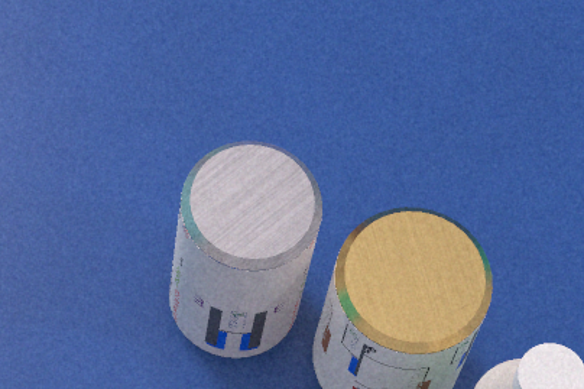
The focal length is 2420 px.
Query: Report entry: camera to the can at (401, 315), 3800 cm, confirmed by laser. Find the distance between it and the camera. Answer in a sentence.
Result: I think there's been a mix-up: it looks like 111.4 cm, not 3800 cm.
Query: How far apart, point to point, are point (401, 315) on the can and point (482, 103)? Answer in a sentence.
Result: I'd say 21 cm.
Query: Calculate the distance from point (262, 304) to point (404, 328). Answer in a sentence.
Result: My estimate is 7.6 cm.
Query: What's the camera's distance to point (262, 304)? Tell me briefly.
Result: Depth: 114.9 cm.
